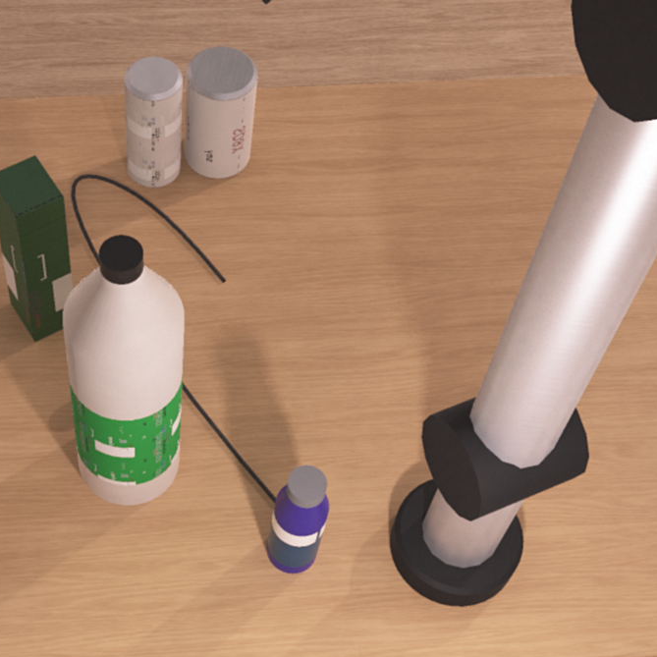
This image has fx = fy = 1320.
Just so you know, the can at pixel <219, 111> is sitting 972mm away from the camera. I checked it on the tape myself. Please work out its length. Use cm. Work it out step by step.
Depth: about 97.2 cm (given)
Endpoints: (215, 178), (223, 47)
Size in the image = sqrt((223 - 215)^2 + (178 - 47)^2) = 131 px
Actual size = depth * size in the image / focal length = 97.2 * 131 / 1320 = 9.6 cm
